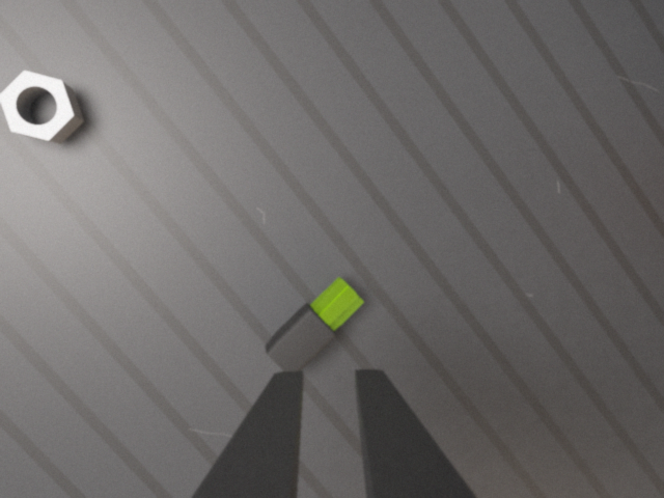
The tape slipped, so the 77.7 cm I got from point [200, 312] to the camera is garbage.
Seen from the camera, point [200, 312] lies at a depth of 17.8 cm.
